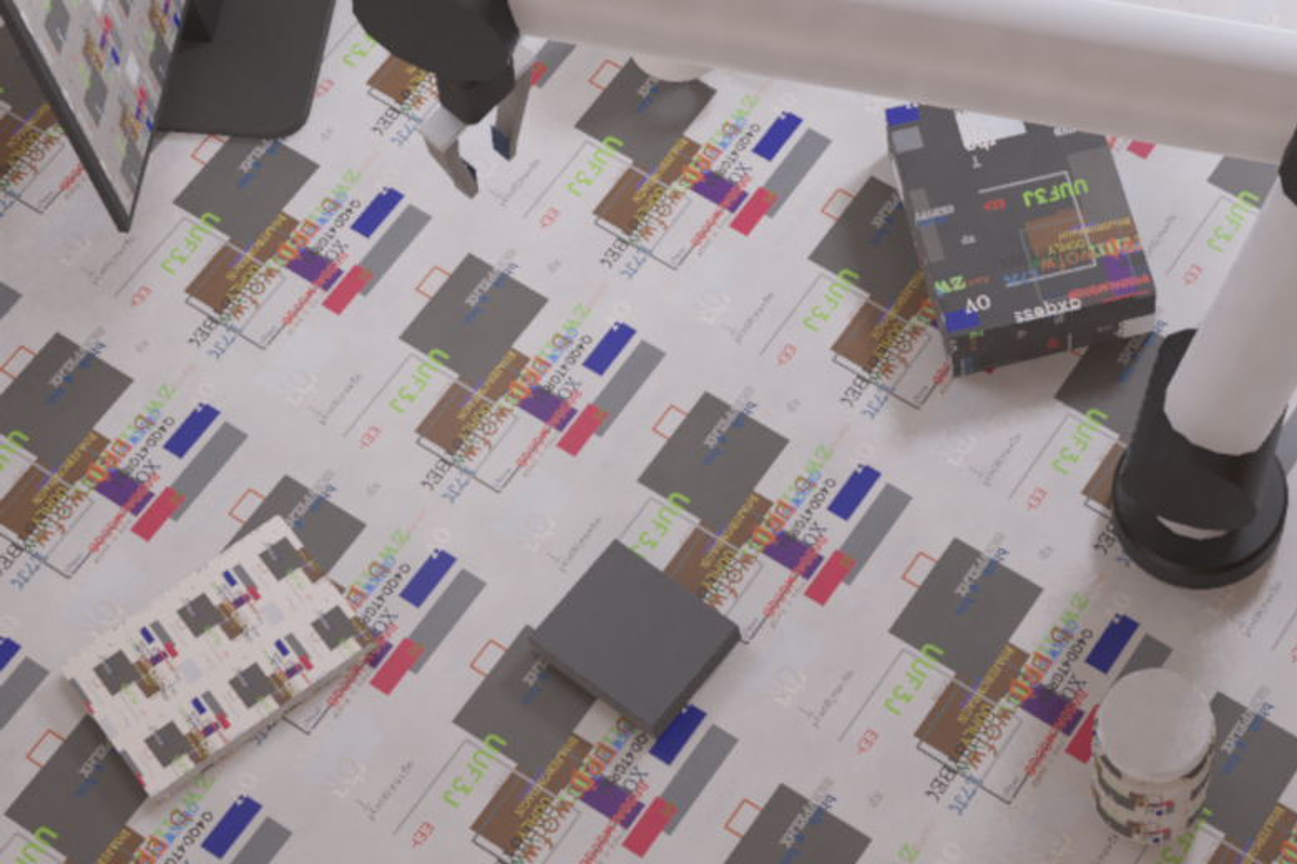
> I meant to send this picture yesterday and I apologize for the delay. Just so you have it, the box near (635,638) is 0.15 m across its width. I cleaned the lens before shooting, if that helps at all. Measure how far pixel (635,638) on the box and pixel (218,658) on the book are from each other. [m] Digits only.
0.37
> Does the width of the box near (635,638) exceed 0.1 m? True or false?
true
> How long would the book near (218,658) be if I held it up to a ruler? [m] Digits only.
0.23
